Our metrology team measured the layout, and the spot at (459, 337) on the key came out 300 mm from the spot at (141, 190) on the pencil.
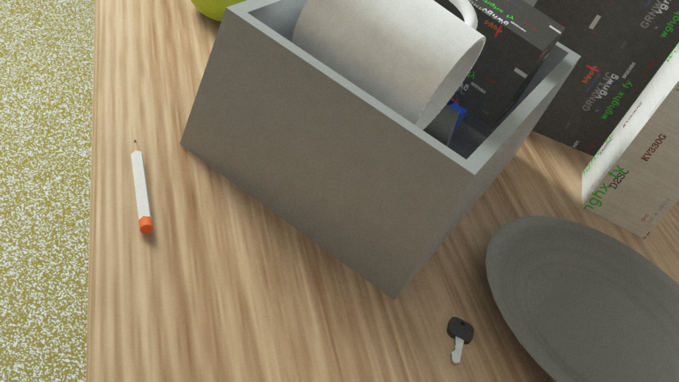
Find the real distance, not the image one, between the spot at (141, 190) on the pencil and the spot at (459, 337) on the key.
300 mm
